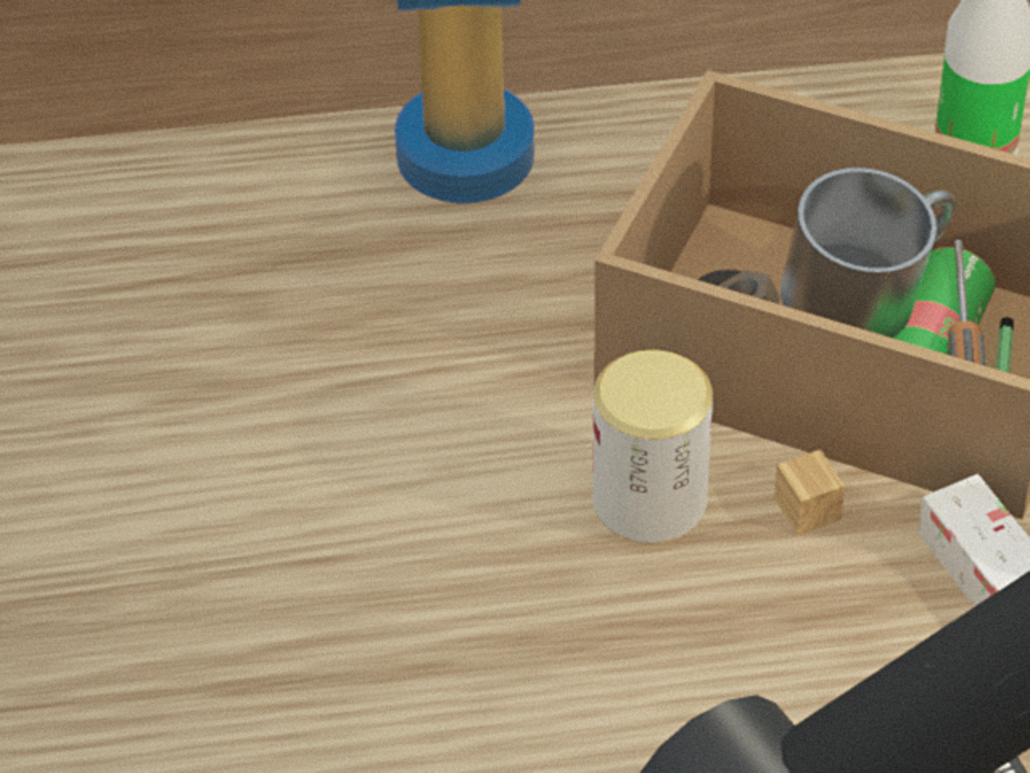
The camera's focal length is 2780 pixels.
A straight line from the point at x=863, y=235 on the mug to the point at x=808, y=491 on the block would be 20 cm long.
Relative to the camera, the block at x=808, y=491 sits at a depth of 177 cm.
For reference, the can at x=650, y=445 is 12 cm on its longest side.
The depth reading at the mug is 180 cm.
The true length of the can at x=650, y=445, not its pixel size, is 12 cm.
